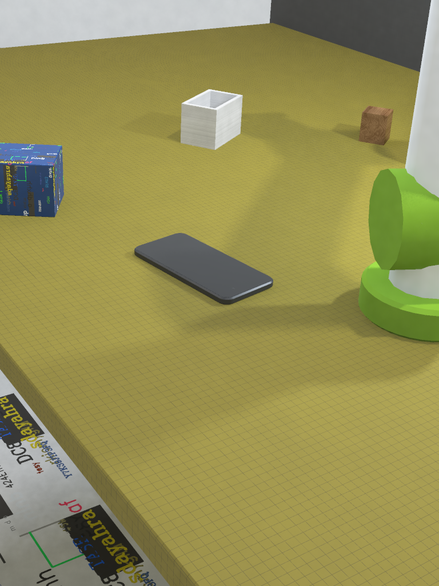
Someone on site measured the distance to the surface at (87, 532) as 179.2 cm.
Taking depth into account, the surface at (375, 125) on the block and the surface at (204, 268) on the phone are 65.6 cm apart.
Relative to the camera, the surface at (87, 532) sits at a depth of 179.2 cm.
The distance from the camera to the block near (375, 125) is 167.2 cm.
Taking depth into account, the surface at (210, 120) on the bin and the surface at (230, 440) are 85.6 cm apart.
